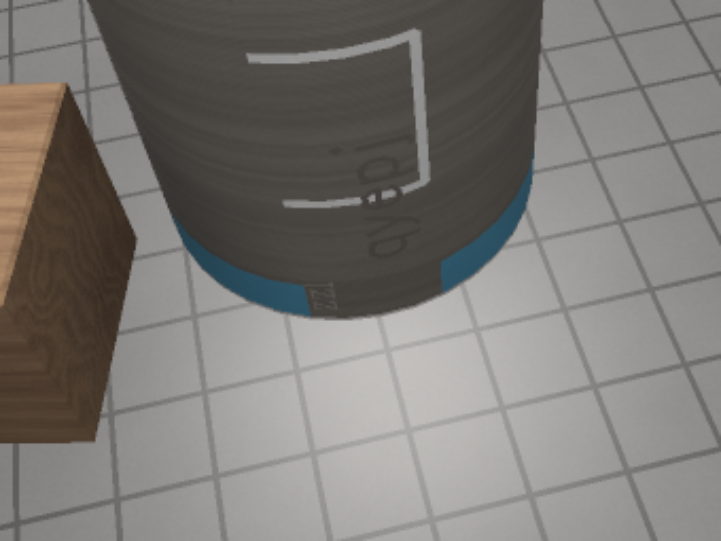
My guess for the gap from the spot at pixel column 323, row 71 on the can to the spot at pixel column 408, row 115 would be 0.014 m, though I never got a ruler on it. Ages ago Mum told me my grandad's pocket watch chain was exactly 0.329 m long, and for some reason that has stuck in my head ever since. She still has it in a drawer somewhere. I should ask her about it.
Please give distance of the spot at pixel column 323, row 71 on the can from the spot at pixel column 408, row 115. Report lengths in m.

0.016

